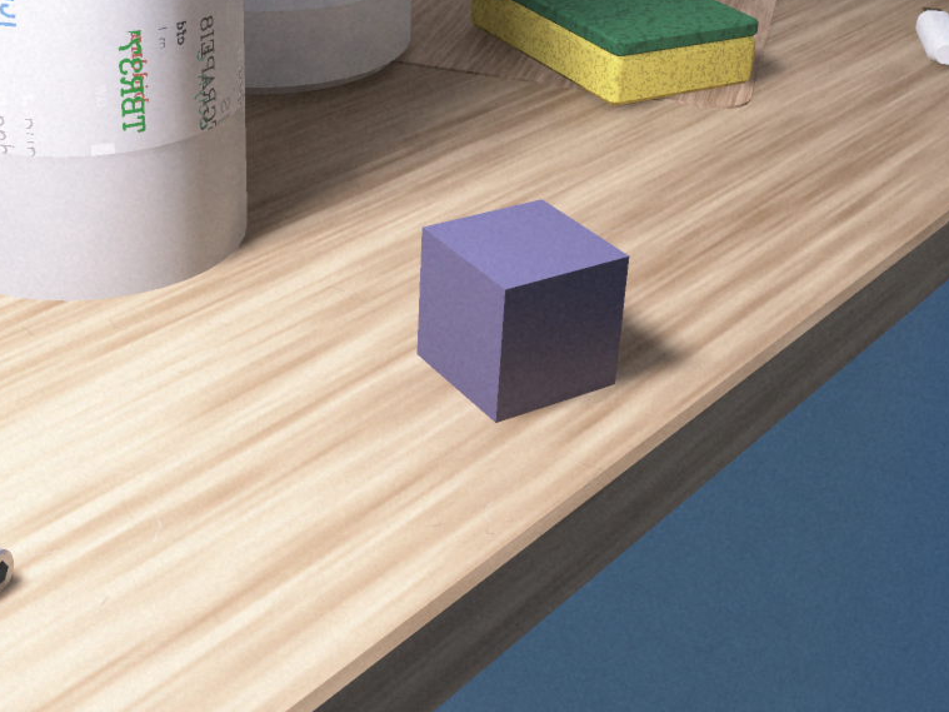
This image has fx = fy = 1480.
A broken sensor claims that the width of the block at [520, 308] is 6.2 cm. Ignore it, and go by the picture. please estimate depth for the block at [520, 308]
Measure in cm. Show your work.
Actual size ≈ 4.9 cm
Edge pixels: (420, 306), (622, 315)
Apparent size = √((622 - 420)² + (315 - 306)²) = 202 px
Distance = focal length · actual size / apparent size = 1480 · 4.9 / 202 = 35.9 cm
